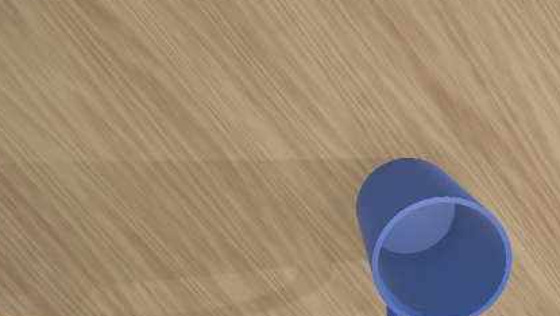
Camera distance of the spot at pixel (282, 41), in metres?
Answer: 0.353
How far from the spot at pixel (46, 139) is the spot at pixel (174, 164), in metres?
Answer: 0.091
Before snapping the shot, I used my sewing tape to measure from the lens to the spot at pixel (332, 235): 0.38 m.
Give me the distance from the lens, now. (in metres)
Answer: 0.38
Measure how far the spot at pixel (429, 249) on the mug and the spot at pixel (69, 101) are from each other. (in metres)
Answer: 0.277
